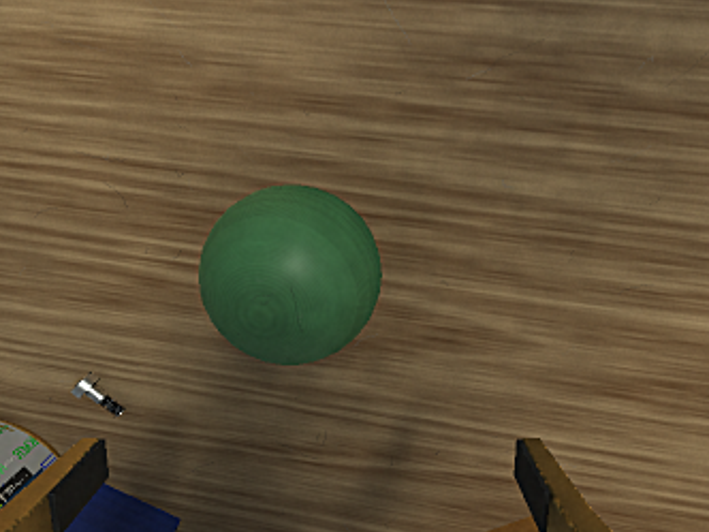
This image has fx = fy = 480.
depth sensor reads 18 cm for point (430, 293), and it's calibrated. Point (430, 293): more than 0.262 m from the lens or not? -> No.
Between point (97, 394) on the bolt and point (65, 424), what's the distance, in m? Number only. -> 0.04
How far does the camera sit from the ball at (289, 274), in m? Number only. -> 0.127
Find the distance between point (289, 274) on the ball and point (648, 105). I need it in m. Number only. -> 0.119
